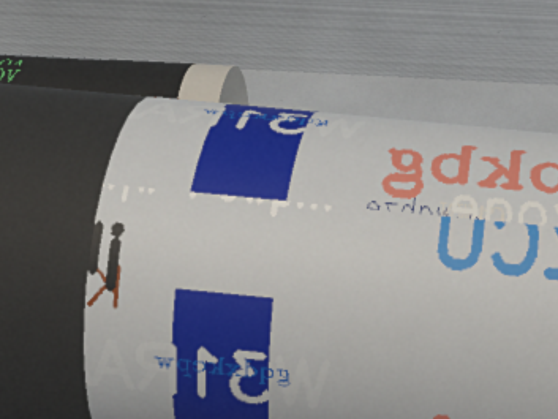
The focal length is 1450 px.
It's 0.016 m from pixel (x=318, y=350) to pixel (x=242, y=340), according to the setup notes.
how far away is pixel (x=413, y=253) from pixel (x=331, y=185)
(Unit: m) 0.024 m
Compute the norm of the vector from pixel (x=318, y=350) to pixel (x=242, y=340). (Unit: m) 0.016 m
